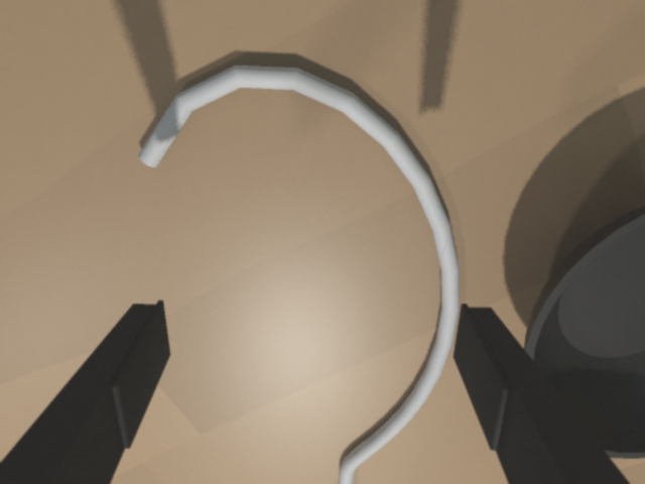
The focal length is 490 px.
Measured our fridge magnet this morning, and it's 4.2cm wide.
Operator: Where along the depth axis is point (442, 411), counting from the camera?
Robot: Roughly 20.5cm from the viewpoint.
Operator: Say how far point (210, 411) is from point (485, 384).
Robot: They're about 13.2cm apart.
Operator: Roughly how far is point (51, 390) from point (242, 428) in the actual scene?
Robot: 7.4cm or so.
